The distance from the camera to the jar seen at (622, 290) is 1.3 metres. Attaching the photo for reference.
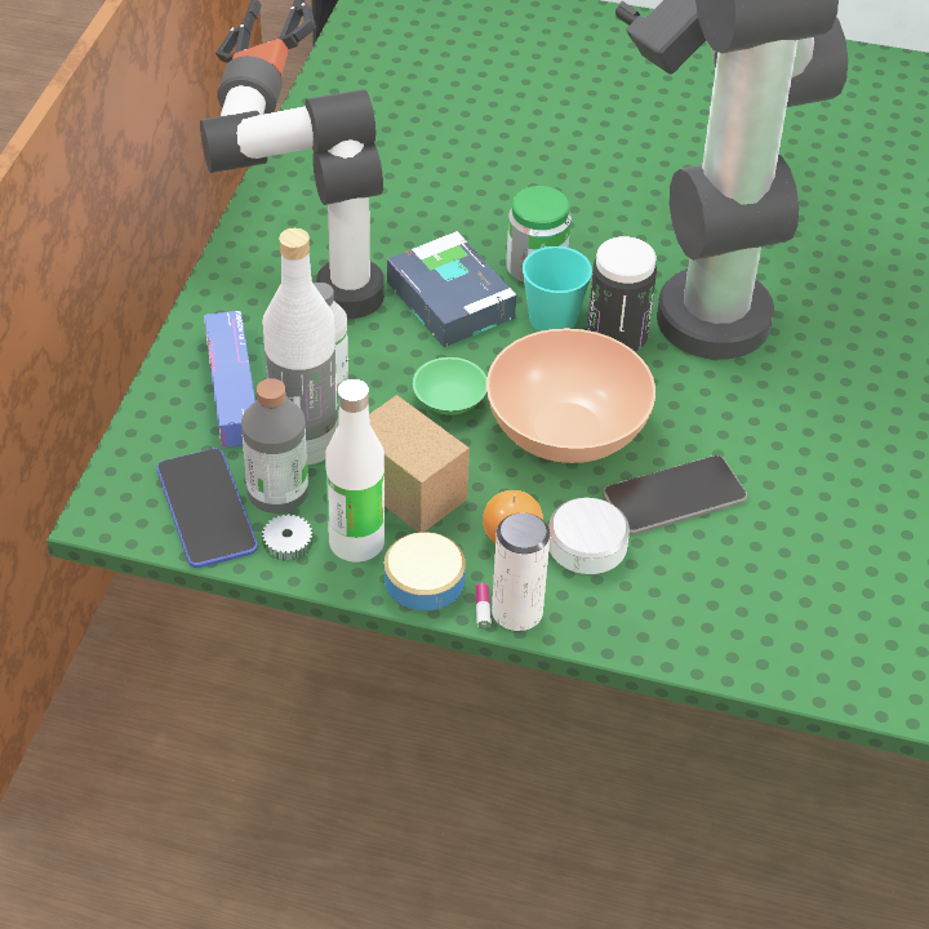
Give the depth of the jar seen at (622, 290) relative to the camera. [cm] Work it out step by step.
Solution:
Distance = 130.0 cm (given)
Answer: 130.0 cm
